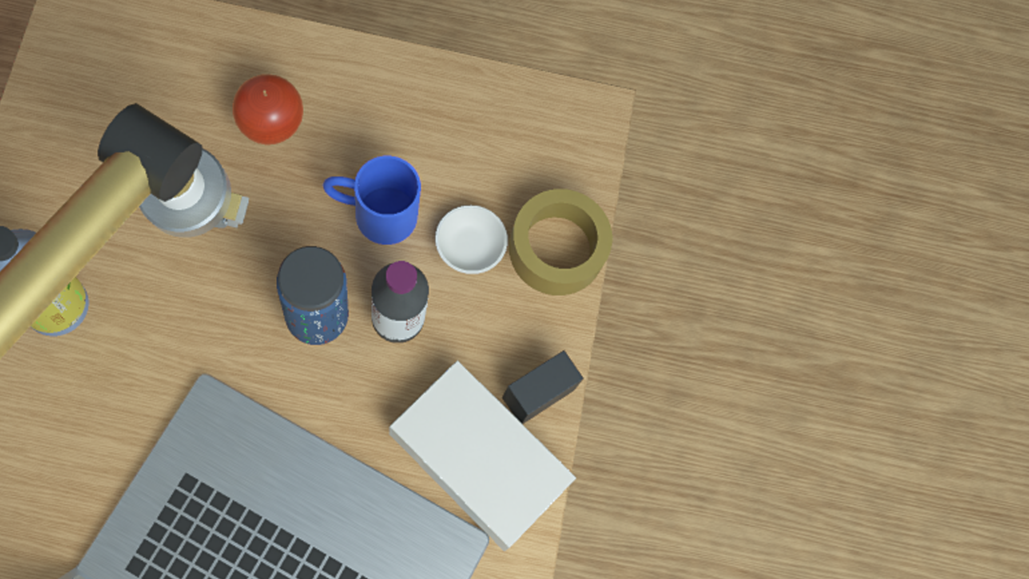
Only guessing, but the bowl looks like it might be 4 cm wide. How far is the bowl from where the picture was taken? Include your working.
True span ≈ 7.9 cm
Opposite edges: (436, 240), (507, 240)
Span in the image = 507 - 436 = 71 px
Focal length ≈ 1210 px
Depth = focal length × true span / span in the image = 1210 × 7.9 / 71 = 134.6 cm
